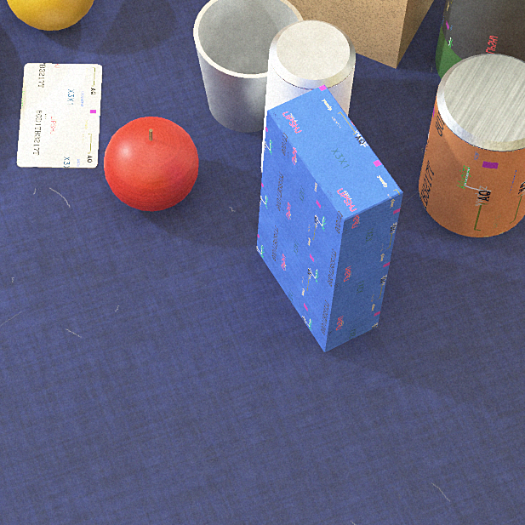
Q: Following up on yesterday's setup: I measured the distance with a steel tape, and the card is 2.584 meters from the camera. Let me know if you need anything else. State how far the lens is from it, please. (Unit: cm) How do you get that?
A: Depth = 258.4 cm (given)
No estimate is needed, so the answer is 258.4 cm.
